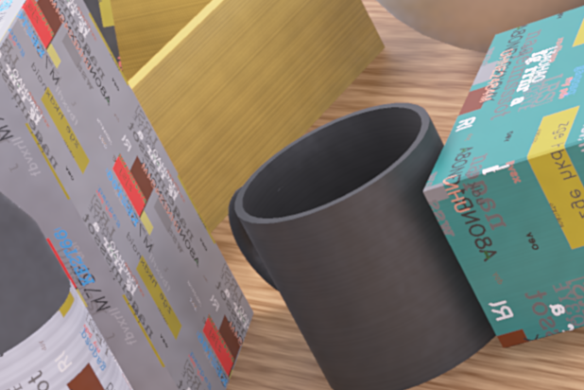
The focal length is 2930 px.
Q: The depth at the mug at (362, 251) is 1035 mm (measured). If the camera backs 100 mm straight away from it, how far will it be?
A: 1135 mm.
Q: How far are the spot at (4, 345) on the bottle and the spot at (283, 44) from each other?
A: 411 mm.
